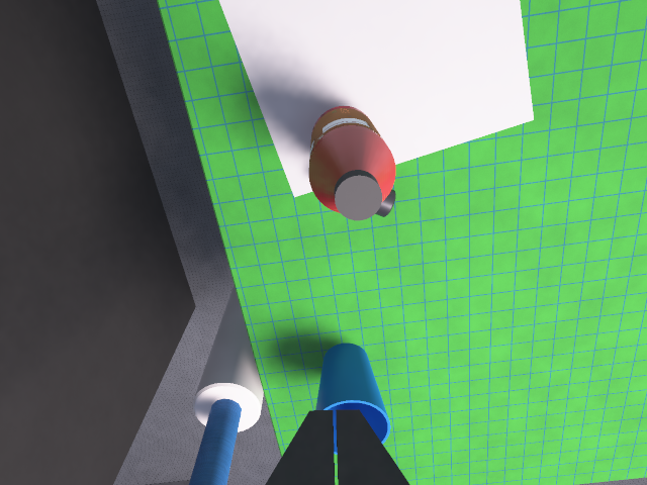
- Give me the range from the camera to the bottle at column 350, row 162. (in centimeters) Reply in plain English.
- About 28.4 centimetres from the camera.
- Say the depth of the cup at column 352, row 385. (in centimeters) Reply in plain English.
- 46.2 centimetres.
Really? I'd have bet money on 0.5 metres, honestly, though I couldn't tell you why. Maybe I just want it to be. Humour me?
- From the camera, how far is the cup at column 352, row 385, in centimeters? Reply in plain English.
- About 46.2 centimetres.
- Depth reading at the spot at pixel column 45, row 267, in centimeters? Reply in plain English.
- Estimated at 70 centimetres.
